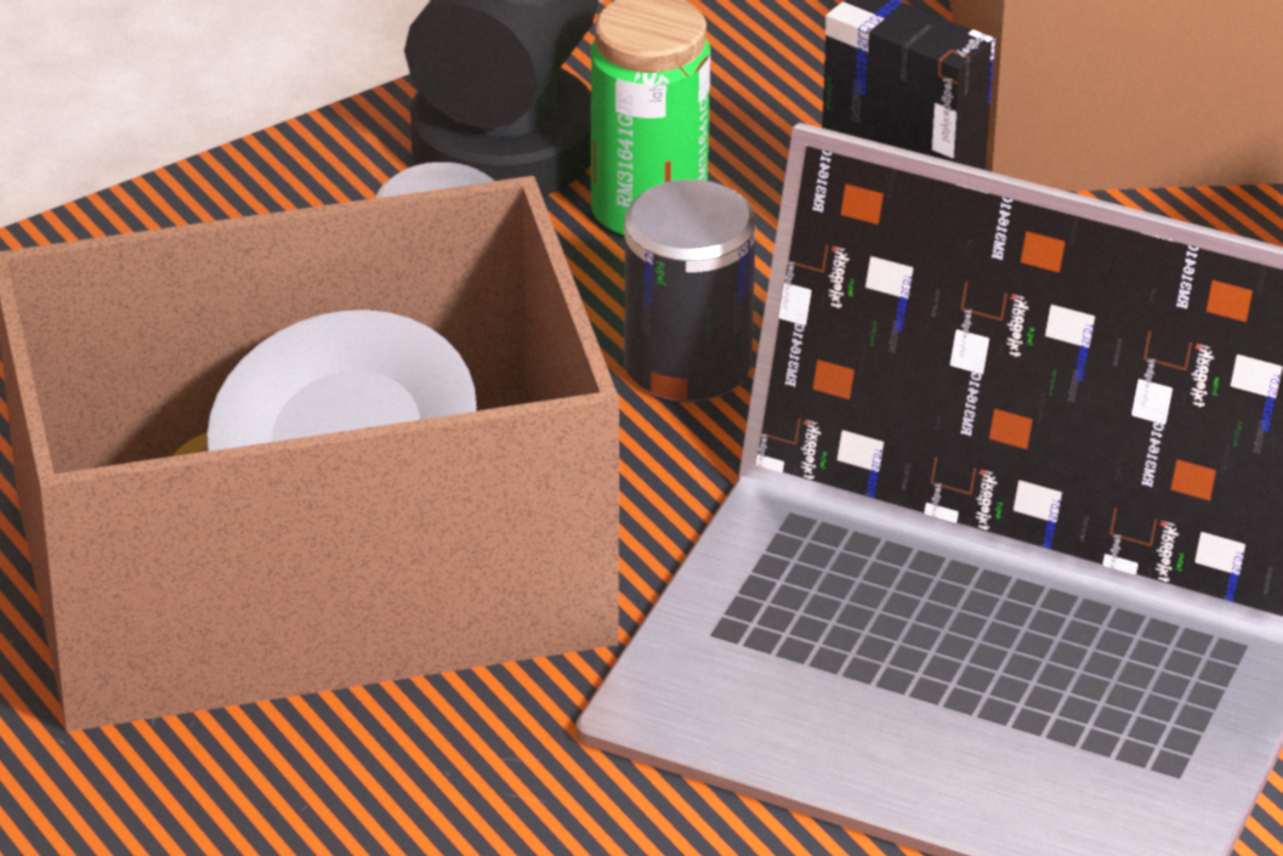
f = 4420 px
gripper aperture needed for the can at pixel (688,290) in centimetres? 7 cm, roughly.
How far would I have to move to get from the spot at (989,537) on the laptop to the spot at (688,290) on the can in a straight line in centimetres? Just about 22 cm.
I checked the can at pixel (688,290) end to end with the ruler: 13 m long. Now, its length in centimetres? Roughly 13 cm. The 13 m figure must have the wrong number or unit.
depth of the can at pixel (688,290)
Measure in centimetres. Estimated at 248 cm.
